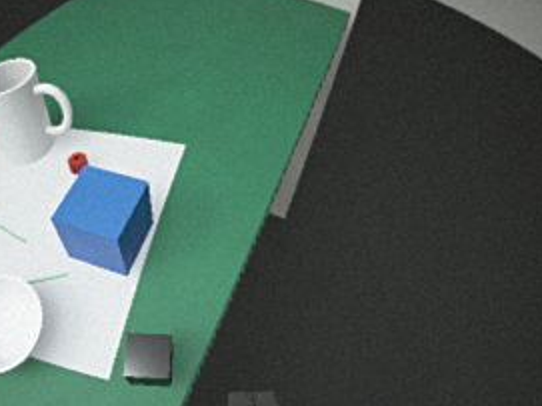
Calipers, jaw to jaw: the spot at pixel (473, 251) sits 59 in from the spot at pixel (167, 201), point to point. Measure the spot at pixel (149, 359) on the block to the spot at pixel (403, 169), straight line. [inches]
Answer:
64.7 in.
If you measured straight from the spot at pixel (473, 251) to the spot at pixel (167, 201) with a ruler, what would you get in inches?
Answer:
59 in.
